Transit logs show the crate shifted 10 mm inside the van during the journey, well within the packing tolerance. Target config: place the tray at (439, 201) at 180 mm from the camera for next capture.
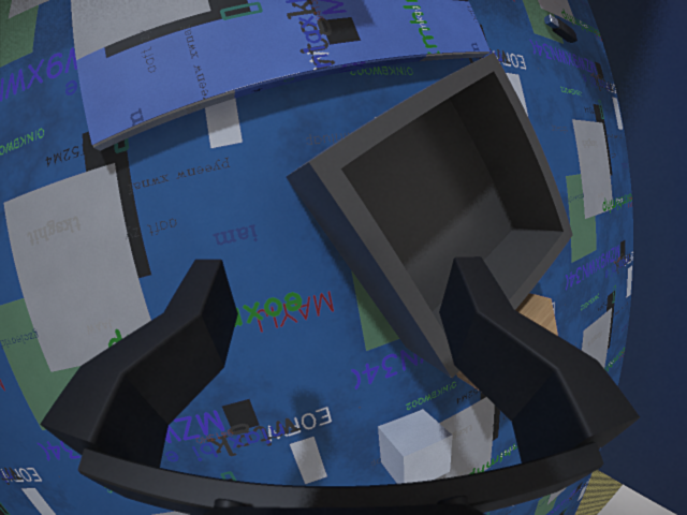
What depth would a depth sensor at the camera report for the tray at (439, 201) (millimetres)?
About 172 mm.
